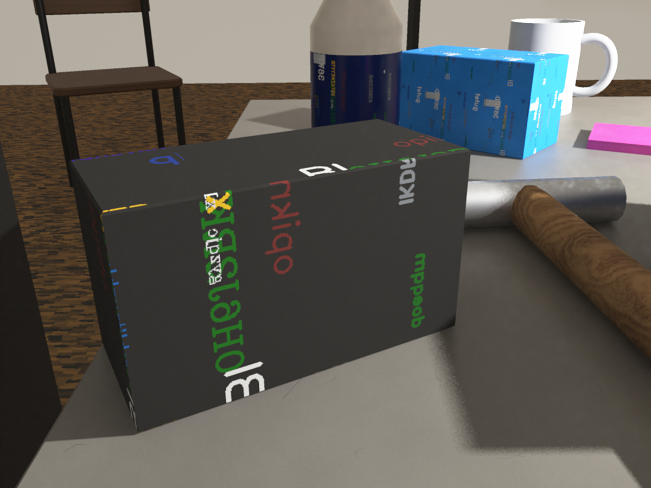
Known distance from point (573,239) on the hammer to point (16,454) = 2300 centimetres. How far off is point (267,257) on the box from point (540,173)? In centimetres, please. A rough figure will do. Roughly 31 centimetres in a straight line.
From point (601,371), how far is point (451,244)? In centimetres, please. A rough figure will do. The distance is about 7 centimetres.
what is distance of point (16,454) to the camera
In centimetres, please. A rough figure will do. The camera is 79 centimetres from point (16,454).
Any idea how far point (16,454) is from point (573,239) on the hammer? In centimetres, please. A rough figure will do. About 78 centimetres, going by the photo. Is 2300 centimetres a typo?
